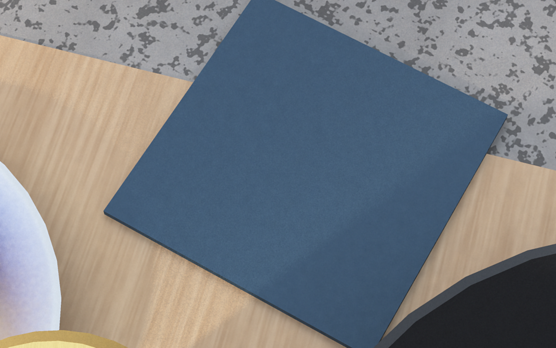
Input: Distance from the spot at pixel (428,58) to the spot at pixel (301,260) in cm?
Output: 9.4 cm.
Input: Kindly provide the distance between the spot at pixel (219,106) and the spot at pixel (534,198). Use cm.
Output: 11.4 cm.
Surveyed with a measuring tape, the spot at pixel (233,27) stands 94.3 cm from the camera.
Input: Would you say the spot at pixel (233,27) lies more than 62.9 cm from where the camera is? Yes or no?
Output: Yes.
